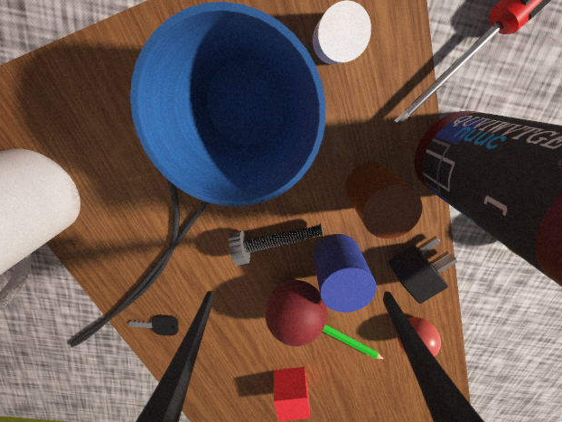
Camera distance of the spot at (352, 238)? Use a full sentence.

The depth of the spot at (352, 238) is 262 mm.

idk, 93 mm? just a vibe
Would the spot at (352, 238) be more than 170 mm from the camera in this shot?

yes

